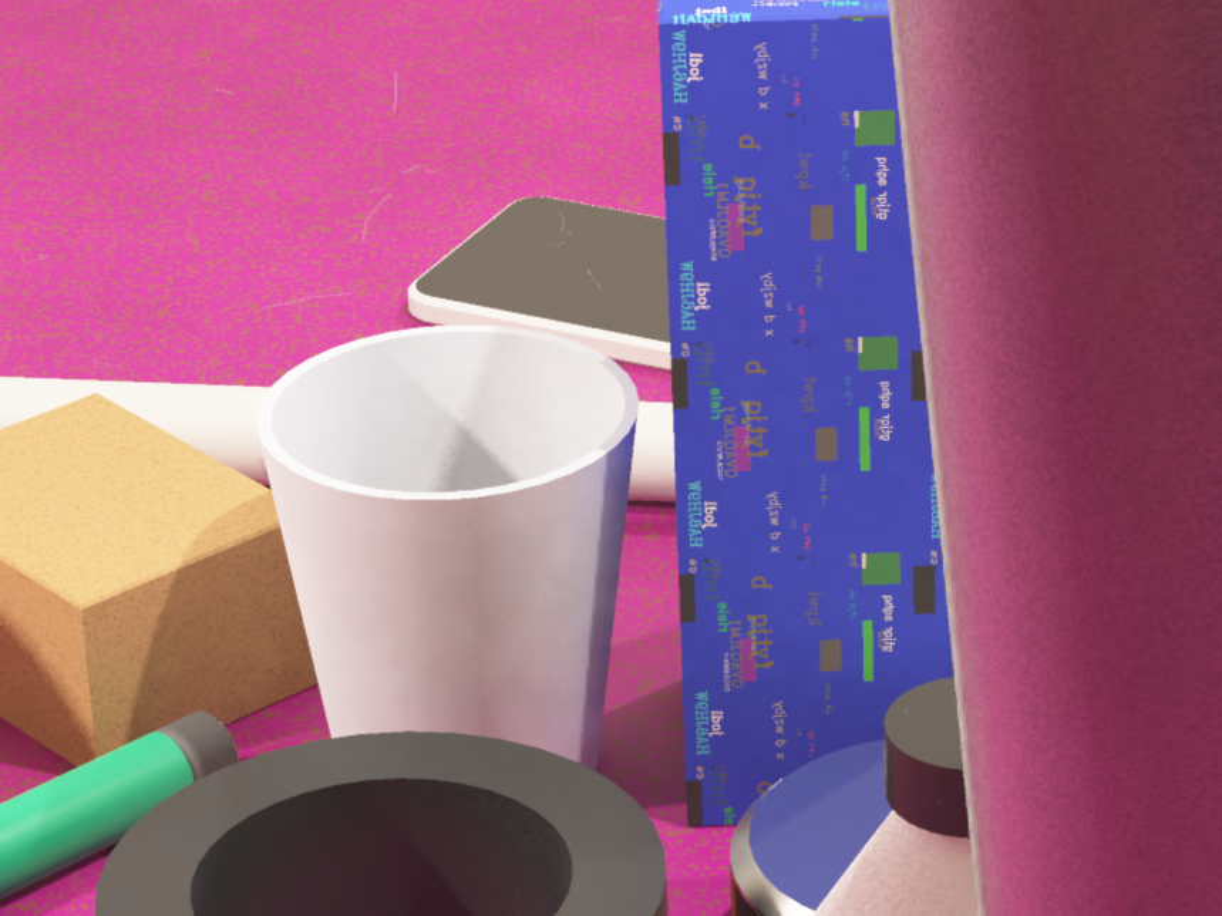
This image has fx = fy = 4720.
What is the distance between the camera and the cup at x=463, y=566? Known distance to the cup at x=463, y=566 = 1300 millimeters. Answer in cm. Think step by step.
Depth = 130.0 cm (from the question)
There's nothing to calculate: the depth is 130.0 cm.
